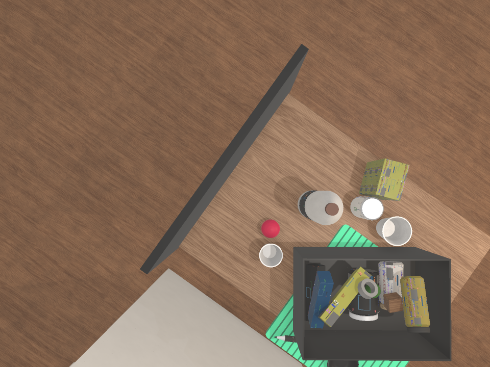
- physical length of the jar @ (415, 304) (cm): 14
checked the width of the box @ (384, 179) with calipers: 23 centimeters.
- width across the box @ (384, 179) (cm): 23
